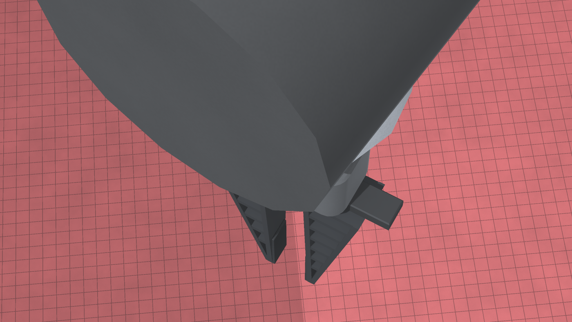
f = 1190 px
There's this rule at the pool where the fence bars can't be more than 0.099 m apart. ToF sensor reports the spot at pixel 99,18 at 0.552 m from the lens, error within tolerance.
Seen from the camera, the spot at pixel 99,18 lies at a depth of 0.552 m.
